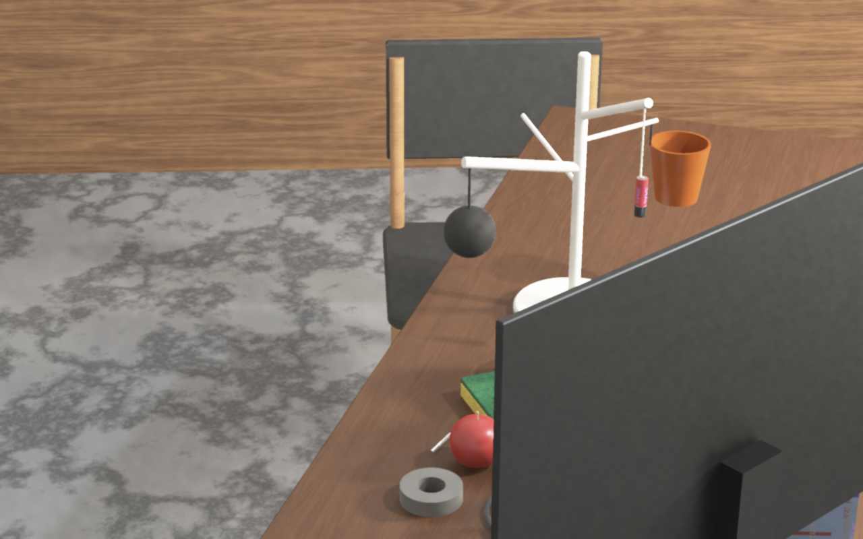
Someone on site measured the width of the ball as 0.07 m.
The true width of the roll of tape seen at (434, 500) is 0.07 m.
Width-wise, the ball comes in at 0.07 m.
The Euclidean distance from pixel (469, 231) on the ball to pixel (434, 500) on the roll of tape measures 0.44 m.
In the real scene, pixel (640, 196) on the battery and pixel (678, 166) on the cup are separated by 0.18 m, point to point.
